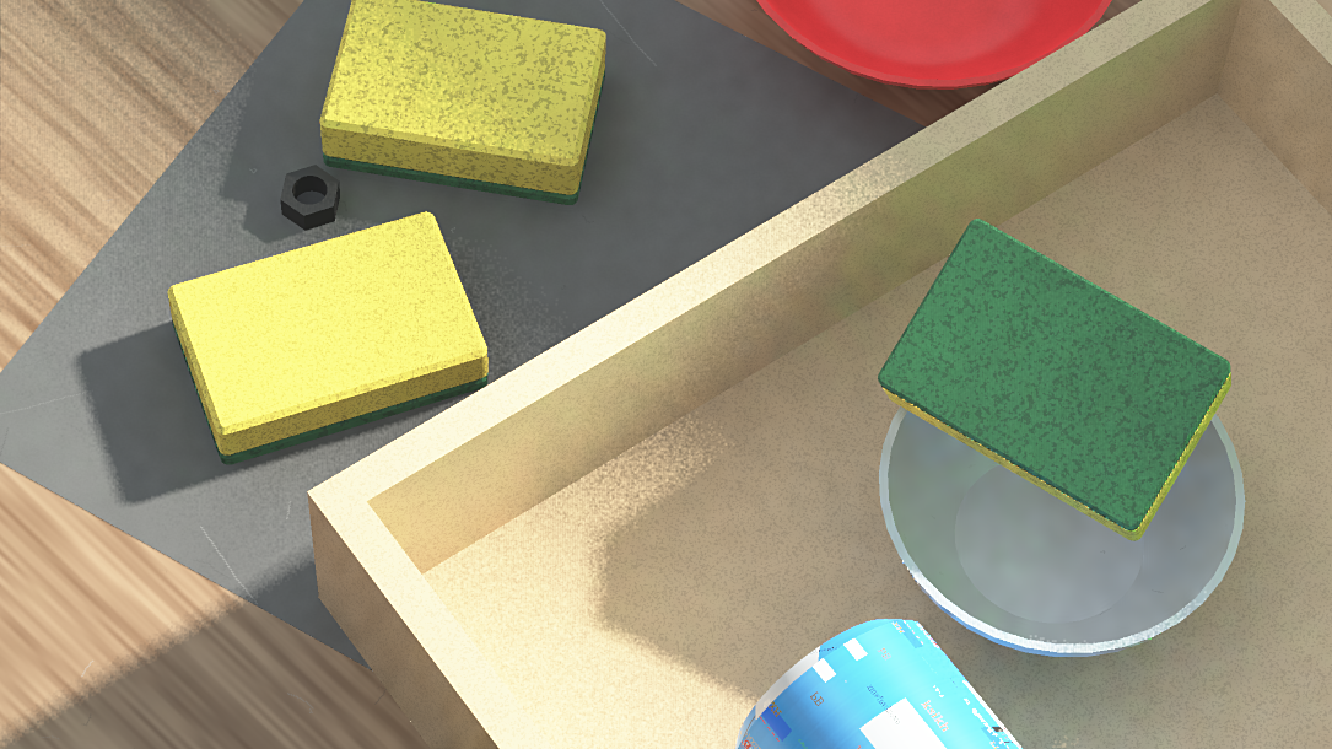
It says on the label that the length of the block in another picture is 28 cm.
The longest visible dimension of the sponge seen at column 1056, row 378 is 10 cm.
